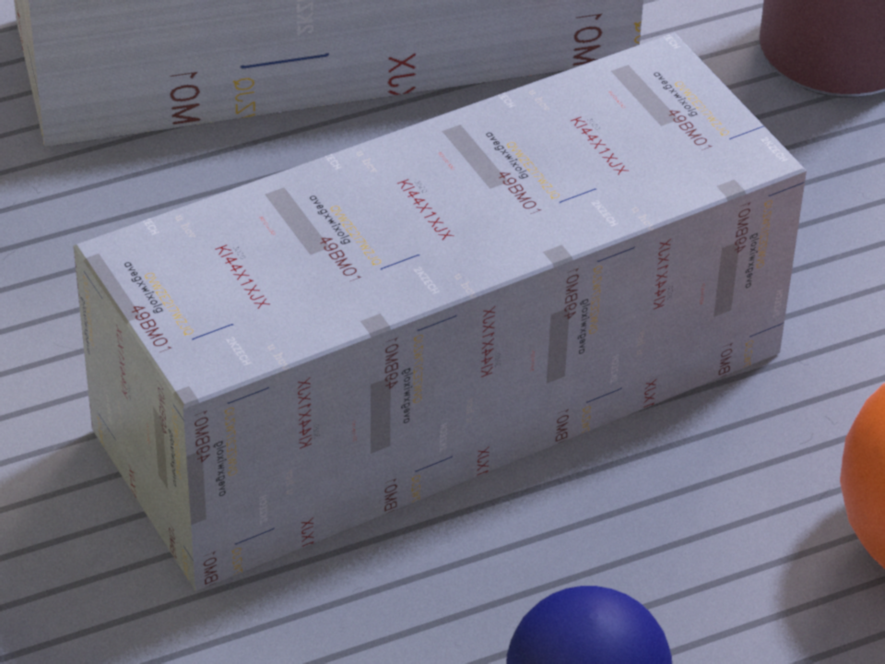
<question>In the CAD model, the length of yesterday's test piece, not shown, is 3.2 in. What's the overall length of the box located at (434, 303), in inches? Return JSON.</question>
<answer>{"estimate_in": 8}</answer>
